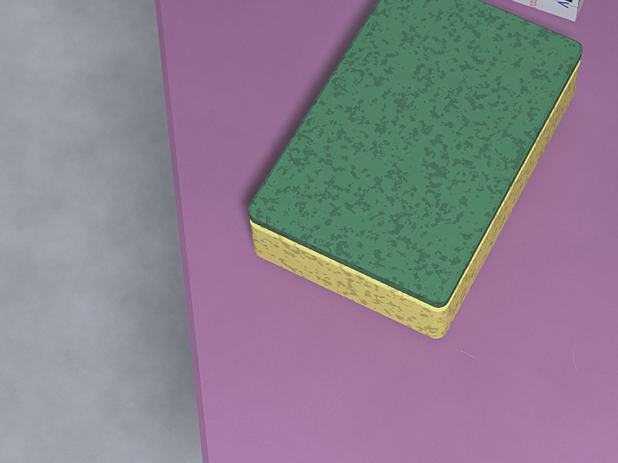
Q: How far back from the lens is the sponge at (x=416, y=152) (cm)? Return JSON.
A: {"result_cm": 51.5}
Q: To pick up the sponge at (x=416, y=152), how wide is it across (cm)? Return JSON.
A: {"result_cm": 7.3}
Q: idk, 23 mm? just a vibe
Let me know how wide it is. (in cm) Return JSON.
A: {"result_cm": 7.3}
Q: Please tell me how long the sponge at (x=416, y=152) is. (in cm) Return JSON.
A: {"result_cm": 11}
